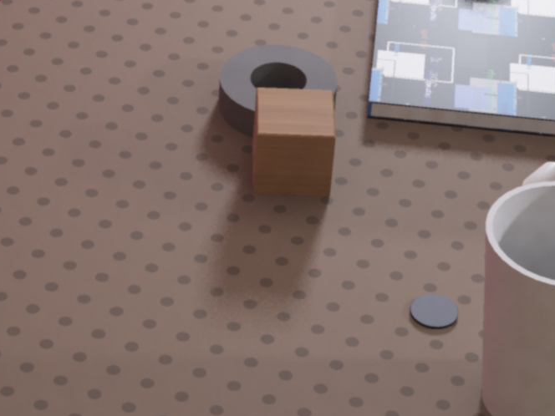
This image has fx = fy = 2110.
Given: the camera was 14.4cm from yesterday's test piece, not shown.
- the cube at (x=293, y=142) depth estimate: 111.9cm
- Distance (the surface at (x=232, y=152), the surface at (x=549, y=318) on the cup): 27.1cm
